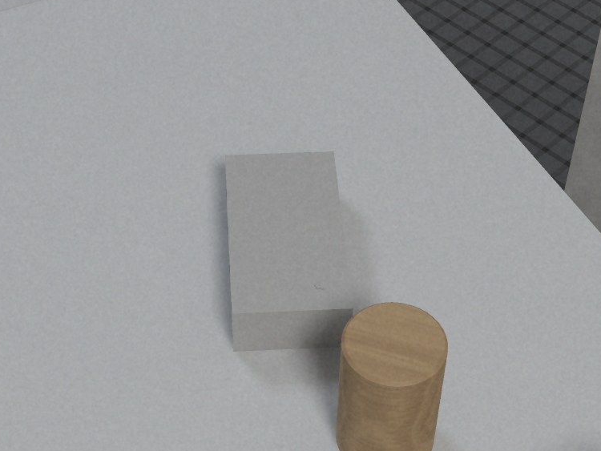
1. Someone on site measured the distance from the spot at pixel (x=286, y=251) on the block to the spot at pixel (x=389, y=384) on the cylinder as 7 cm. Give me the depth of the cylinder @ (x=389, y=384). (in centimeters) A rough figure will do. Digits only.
31
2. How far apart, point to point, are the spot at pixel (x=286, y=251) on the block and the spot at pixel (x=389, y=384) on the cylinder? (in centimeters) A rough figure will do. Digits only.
7
